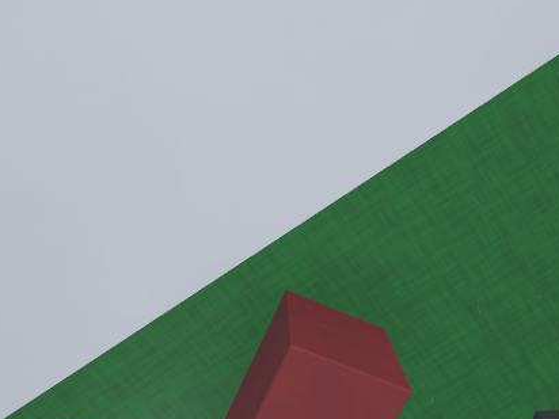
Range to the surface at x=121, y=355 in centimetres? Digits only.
29.5
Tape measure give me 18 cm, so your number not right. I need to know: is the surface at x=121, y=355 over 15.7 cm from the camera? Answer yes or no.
Yes
